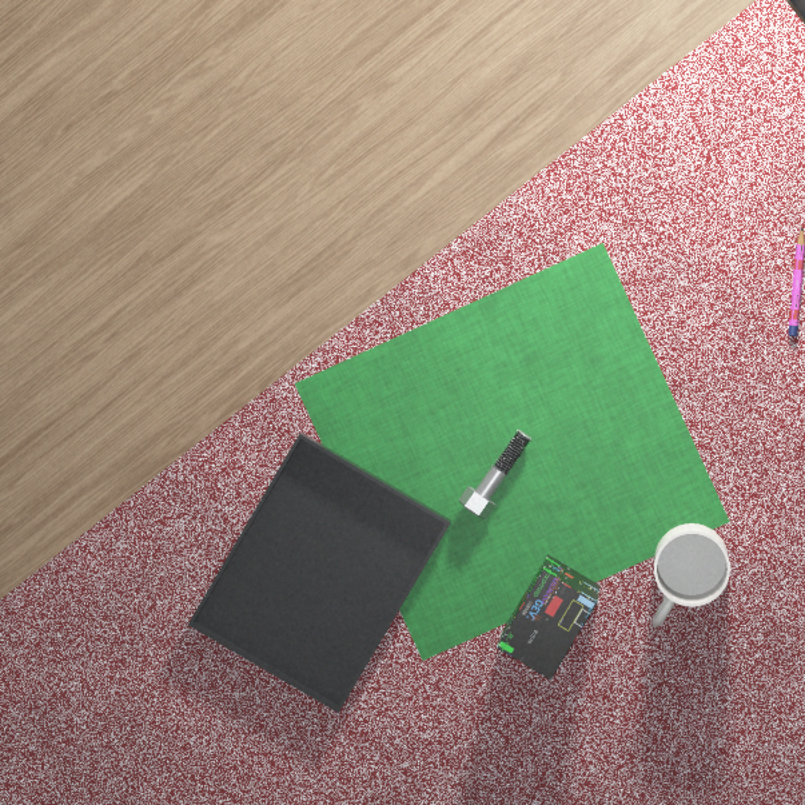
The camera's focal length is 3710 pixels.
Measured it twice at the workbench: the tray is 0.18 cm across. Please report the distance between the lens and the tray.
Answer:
Roughly 3.96 m
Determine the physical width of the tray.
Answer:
That 0.18 cm doesn't fit this picture. I'd estimate 0.18 m.
